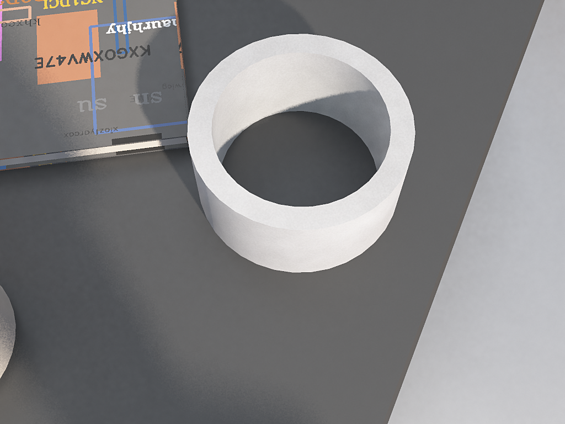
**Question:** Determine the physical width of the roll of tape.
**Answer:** 9.4 cm

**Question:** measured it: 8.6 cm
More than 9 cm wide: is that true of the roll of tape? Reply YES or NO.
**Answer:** NO

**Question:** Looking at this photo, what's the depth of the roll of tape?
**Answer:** 33.4 cm

